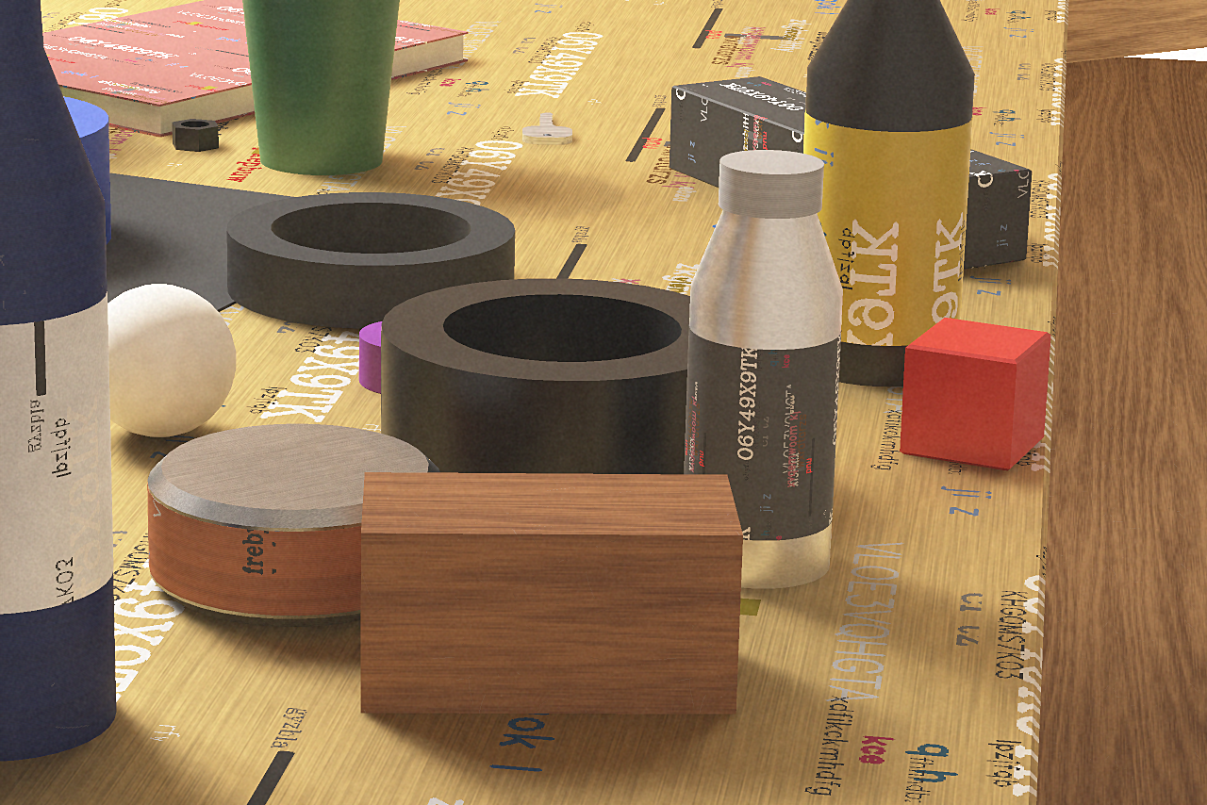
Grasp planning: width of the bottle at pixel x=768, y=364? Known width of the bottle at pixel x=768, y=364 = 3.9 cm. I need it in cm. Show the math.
Actual span: about 3.9 cm (from the question)
So the width is 3.9 cm.
